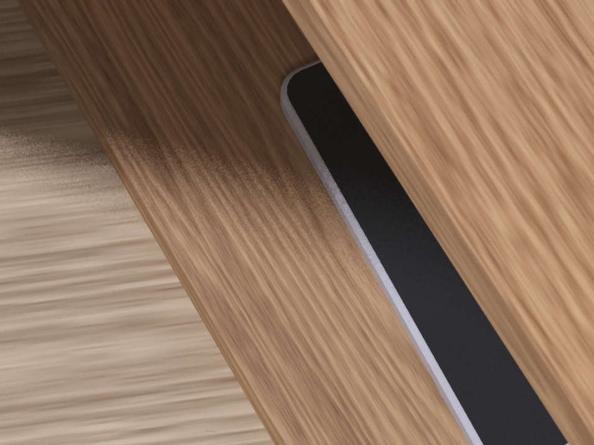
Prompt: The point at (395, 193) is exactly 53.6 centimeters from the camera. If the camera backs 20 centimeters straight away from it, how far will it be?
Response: 73.6 centimeters

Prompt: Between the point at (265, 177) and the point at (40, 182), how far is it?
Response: about 5.8 centimeters

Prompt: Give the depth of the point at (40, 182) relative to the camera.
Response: about 55.7 centimeters

